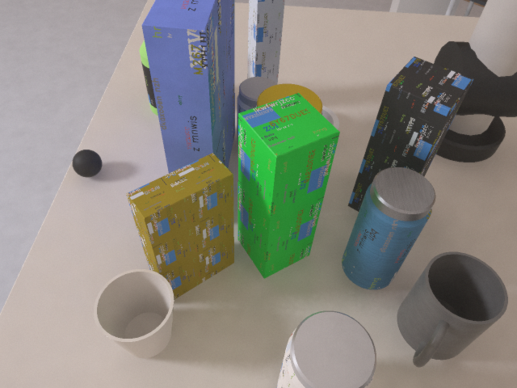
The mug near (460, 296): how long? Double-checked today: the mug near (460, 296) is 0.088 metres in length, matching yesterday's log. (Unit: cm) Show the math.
True span = 8.8 cm, as given
Answer: 8.8 cm
